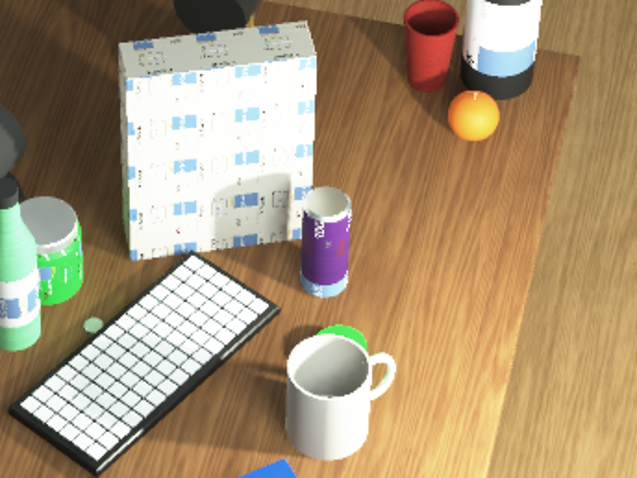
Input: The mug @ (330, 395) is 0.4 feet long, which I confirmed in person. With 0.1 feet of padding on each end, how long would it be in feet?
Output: 0.6
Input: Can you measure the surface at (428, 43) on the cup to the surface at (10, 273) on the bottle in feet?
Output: 1.9
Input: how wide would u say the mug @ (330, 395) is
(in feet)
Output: 0.3
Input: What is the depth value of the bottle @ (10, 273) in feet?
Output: 9.3
